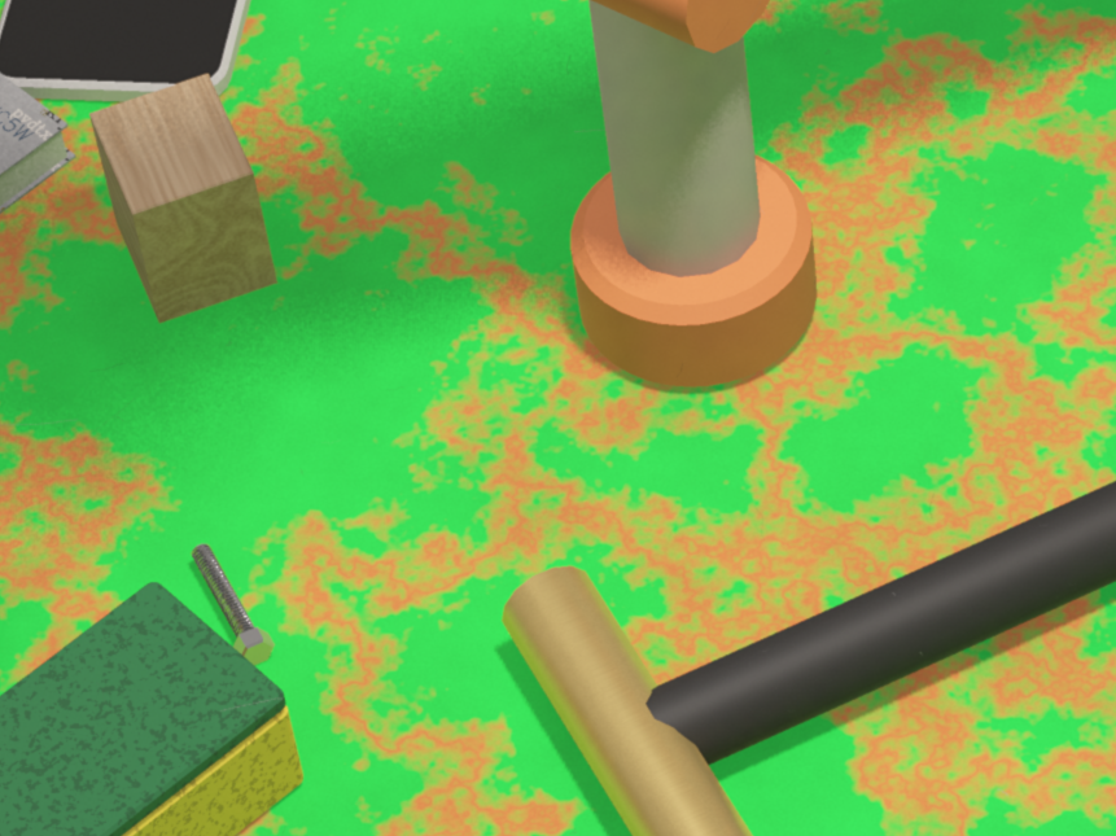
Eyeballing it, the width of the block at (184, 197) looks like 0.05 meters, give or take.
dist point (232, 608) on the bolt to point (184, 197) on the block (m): 0.12
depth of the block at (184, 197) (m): 1.36
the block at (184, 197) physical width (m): 0.04
